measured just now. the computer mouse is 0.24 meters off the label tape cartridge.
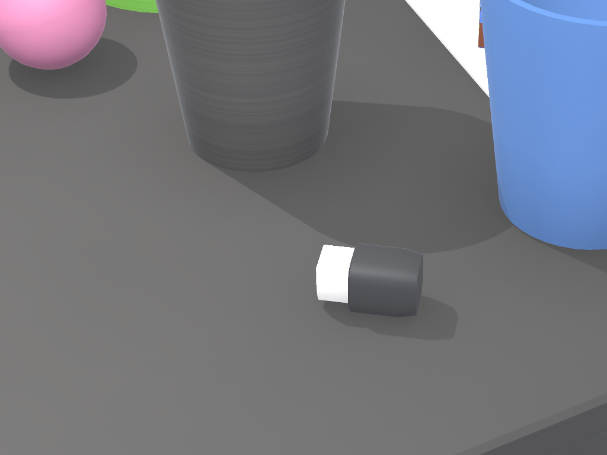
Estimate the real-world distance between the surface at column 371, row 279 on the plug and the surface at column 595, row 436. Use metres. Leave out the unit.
0.087

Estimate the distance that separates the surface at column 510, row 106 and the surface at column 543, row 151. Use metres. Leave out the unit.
0.019

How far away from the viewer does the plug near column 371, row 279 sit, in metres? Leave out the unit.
0.478

